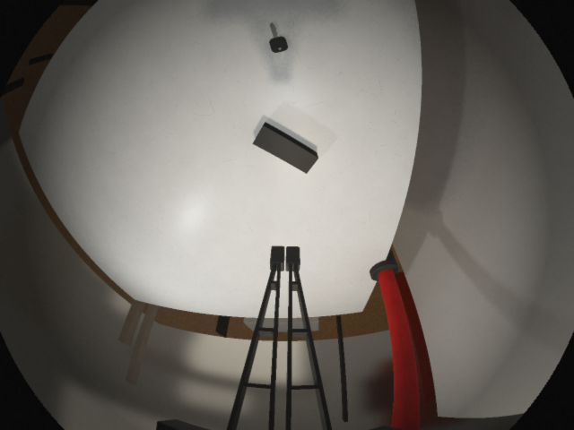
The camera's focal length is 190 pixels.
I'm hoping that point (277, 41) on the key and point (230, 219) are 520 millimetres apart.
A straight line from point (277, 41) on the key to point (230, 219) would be 345 millimetres long.
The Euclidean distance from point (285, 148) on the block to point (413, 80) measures 242 millimetres.
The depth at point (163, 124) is 265 millimetres.
